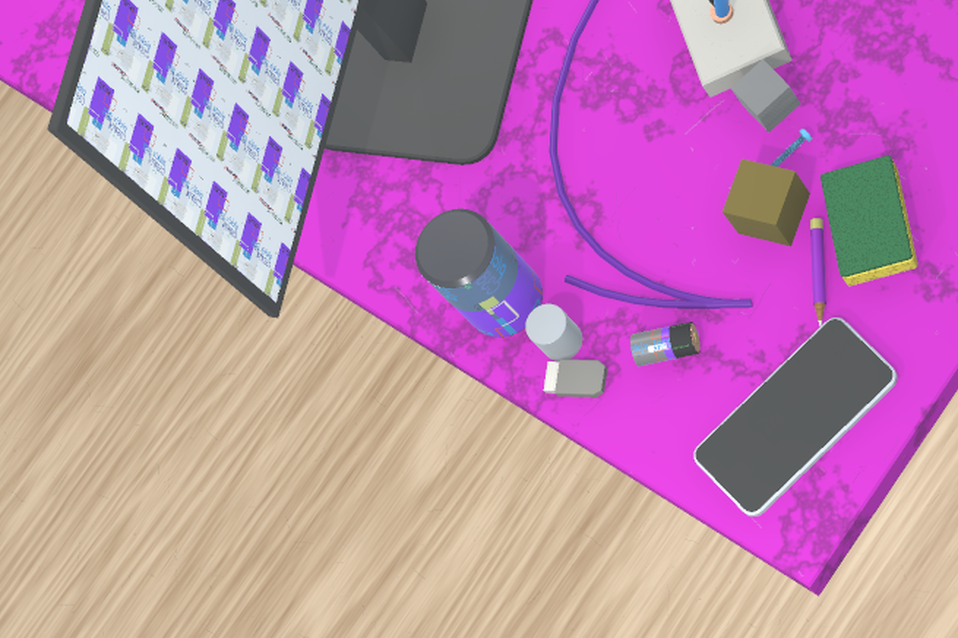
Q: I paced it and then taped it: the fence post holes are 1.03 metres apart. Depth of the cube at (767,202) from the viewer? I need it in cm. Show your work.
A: Actual size ≈ 5.9 cm
Edge pixels: (731, 190), (801, 214)
Size in the image = √((801 − 731)² + (214 − 190)²) = 74 px
Focal length ≈ 3210 px
Distance = focal length × actual size ÷ size in the image = 3210 × 5.9 ÷ 74 = 255.9 cm
